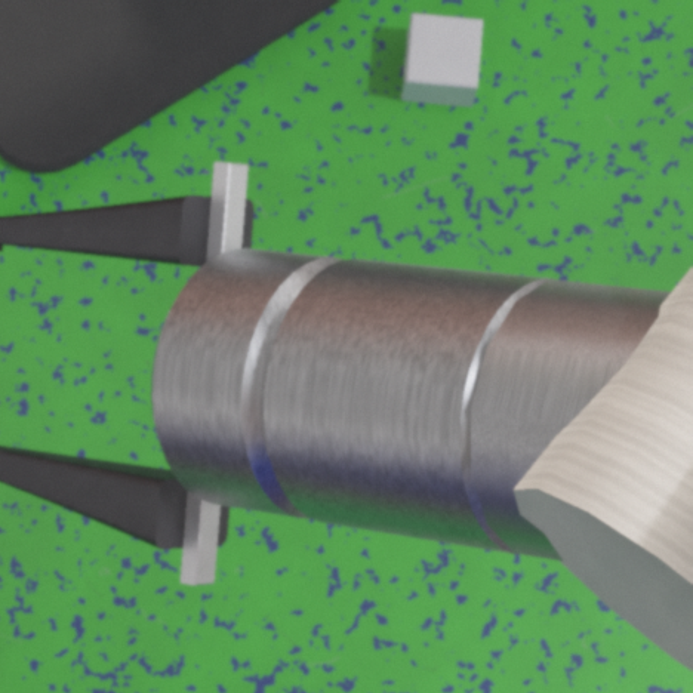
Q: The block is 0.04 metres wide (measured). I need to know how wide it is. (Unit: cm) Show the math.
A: Real size ≈ 4.0 cm, as given
There's nothing to calculate: the width is 4.0 cm.
